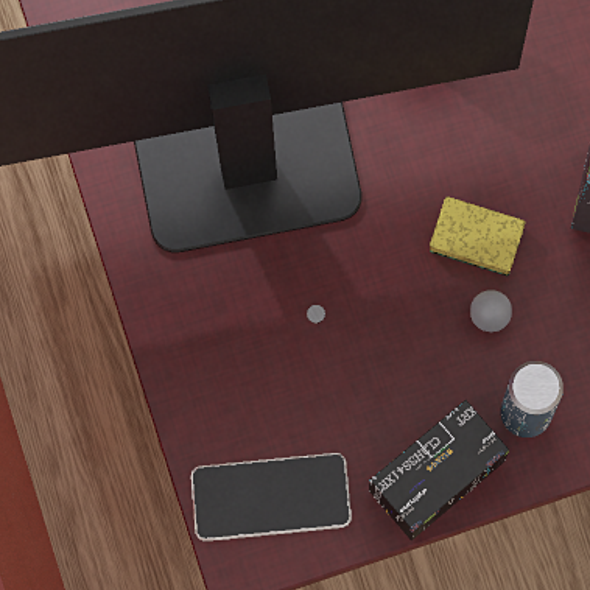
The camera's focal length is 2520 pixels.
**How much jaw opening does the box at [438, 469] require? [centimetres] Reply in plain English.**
7 centimetres wide.

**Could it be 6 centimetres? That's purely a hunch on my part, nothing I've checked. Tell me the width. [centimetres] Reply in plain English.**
Looks like 7 centimetres.

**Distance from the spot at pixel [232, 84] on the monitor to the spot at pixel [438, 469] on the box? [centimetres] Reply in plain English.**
approx 44 centimetres

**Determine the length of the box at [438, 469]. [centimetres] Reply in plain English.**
Approximately 13 centimetres.

